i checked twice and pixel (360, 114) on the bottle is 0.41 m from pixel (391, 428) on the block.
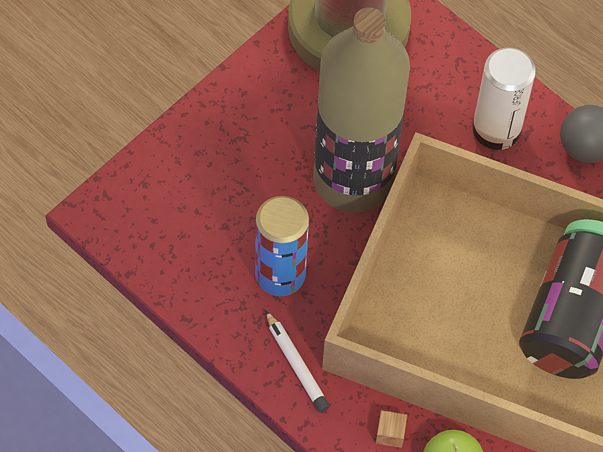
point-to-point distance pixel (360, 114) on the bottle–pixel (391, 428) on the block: 0.41 m.
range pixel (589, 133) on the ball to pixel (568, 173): 0.08 m.
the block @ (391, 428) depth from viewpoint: 2.58 m.
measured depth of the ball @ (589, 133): 2.74 m.
